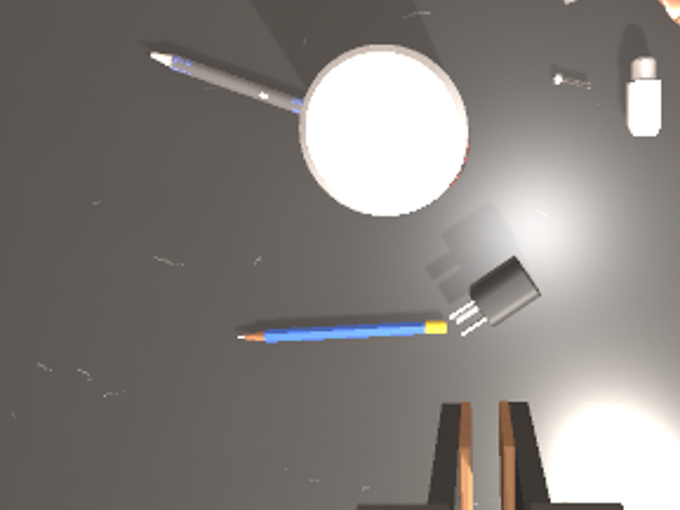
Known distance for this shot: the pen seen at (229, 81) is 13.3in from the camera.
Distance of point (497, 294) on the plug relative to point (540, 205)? 2.5in.
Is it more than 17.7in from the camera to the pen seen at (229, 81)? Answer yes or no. No.
